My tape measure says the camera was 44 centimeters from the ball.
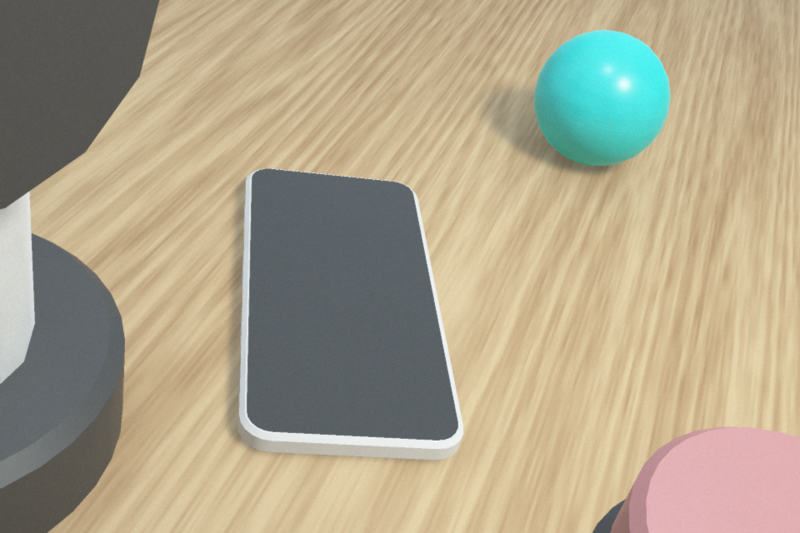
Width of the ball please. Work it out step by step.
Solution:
Depth ≈ 44.0 cm, as given
Edges: (534, 97), (669, 97)
Size in the image = 669 - 534 = 135 px
Focal length ≈ 1010 px
True size = depth × size in the image / focal length = 44.0 × 135 / 1010 = 5.9 cm
